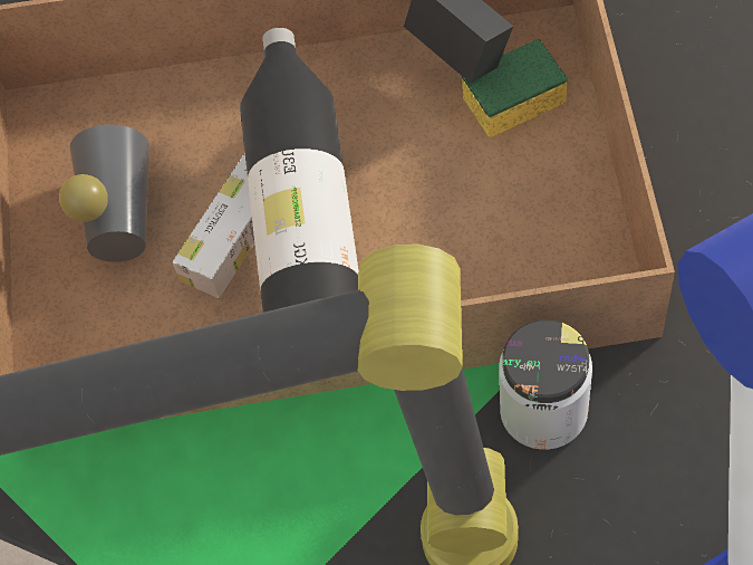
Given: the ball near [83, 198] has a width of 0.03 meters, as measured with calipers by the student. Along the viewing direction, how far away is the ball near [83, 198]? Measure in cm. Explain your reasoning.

Actual span ≈ 3.0 cm, as given
Edge pixels: (66, 181), (100, 215)
Span in pixels = sqrt((100 - 66)^2 + (215 - 181)^2) = 48 px
Focal length ≈ 1440 px
Depth = focal length * actual span / span in pixels = 1440 * 3.0 / 48 = 90.0 cm
